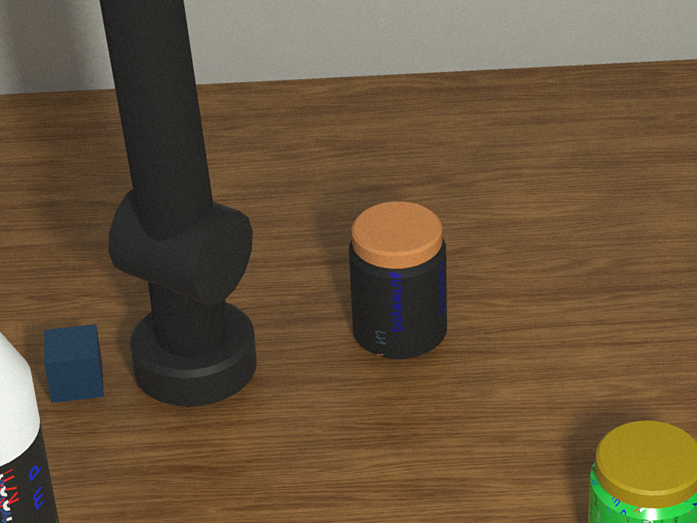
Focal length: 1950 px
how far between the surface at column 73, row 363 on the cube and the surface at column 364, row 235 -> 0.227 metres
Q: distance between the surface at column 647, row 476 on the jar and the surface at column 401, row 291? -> 0.271 metres
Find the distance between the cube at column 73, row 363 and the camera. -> 1.401 metres
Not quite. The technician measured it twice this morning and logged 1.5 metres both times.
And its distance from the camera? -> 1.5 metres
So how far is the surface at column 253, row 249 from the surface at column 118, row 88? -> 0.335 metres
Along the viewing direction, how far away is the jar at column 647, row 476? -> 1.281 metres
